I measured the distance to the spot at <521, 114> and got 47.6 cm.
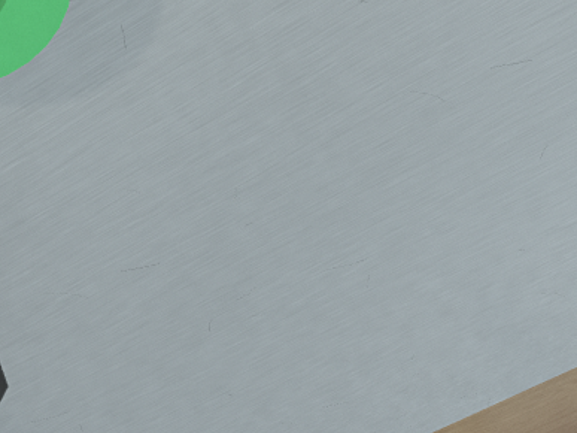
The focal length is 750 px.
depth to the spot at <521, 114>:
47.6 cm.
